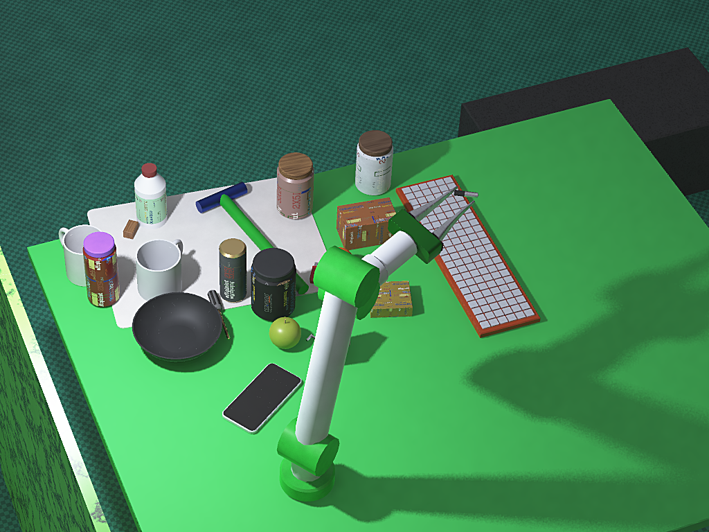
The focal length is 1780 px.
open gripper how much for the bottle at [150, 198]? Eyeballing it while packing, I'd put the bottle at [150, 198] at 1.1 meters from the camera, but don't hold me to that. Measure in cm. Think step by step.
Depth ≈ 358.4 cm
Edge pixels: (135, 196), (166, 195)
Size in the image = √((166 - 135)² + (196 - 195)²) = 31 px
Real size = depth · size in the image / focal length = 358.4 · 31 / 1780 = 6.2 cm
